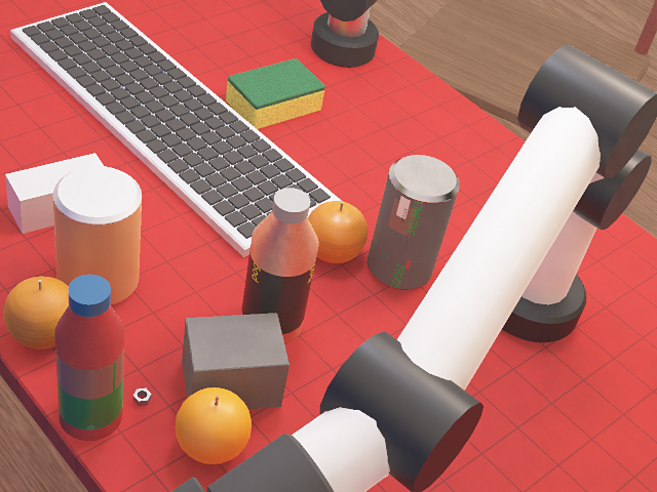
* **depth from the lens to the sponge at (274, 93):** 114.4 centimeters
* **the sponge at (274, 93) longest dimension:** 10.4 centimeters
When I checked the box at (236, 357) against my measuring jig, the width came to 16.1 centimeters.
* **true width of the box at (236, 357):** 16.1 centimeters
